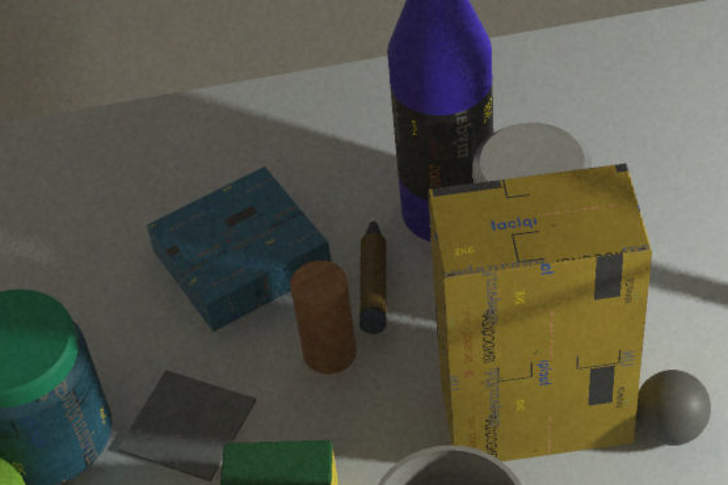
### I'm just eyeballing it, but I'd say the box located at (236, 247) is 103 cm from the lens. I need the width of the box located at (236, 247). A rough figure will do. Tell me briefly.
My estimate is 9 cm.

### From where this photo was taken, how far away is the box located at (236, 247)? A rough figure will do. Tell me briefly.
That's 100 cm.

